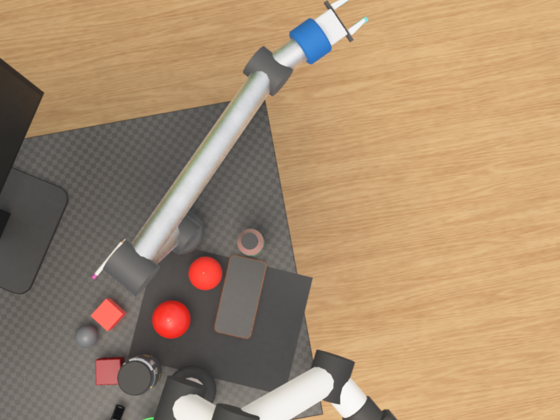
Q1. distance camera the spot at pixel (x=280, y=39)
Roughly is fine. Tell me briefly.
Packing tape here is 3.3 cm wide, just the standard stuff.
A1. 254 cm, roughly.

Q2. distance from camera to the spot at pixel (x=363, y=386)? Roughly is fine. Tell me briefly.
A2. It's roughly 246 cm from the lens.

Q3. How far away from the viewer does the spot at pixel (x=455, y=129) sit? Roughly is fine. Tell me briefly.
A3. Depth: 251 cm.

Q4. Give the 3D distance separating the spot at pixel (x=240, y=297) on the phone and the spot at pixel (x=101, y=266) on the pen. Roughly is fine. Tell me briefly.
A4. Around 27 cm.

